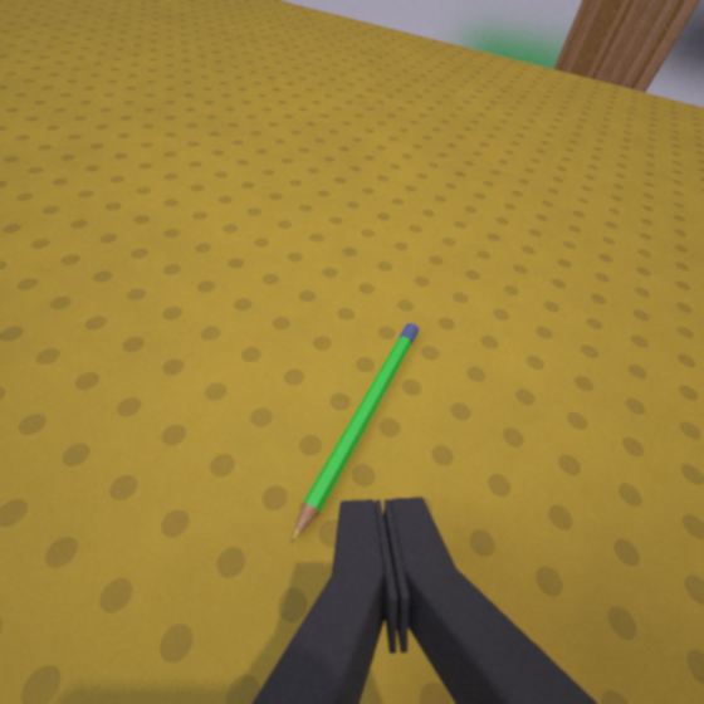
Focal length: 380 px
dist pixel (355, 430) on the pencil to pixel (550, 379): 0.113 m
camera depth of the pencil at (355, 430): 0.168 m
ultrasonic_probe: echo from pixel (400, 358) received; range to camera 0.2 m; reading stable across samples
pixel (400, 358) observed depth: 0.2 m
